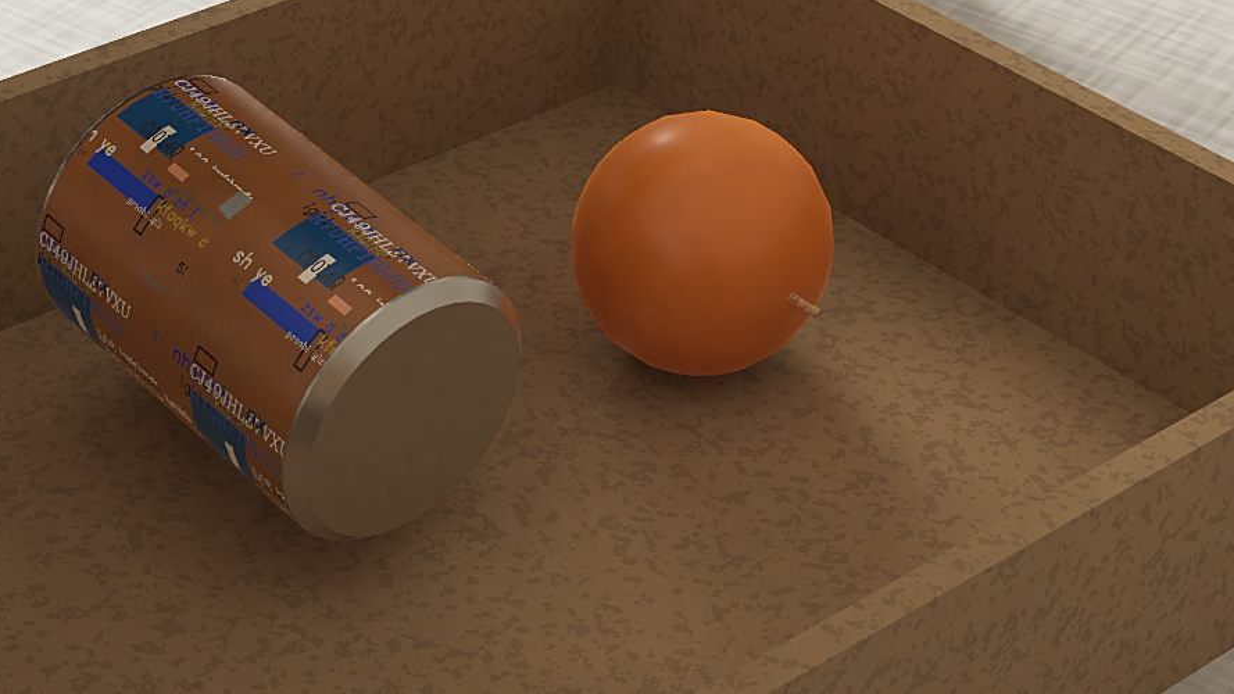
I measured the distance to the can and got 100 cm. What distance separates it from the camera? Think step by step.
Distance ~ 100.0 cm (as stated)
No estimate is needed, so the answer is 100.0 cm.
